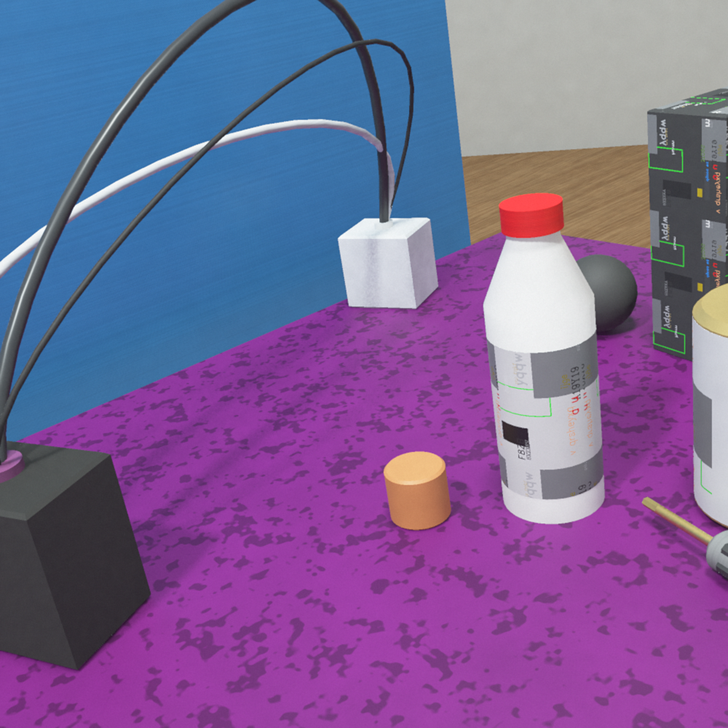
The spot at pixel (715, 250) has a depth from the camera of 59.8 centimetres.
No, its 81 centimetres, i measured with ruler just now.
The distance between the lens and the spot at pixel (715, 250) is 81 centimetres.
